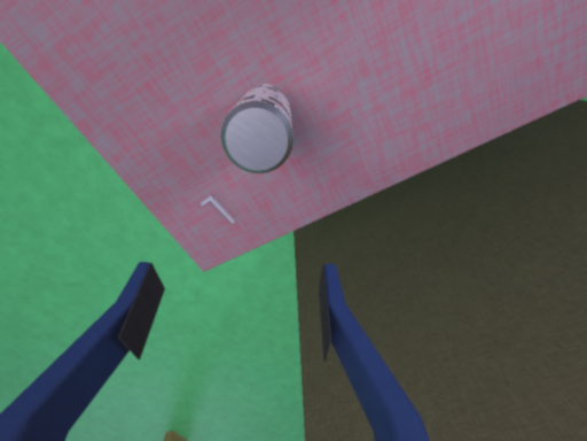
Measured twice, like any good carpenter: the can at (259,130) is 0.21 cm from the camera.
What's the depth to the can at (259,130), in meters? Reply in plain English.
That 0.21 cm doesn't fit this picture. I'd estimate 0.21m.
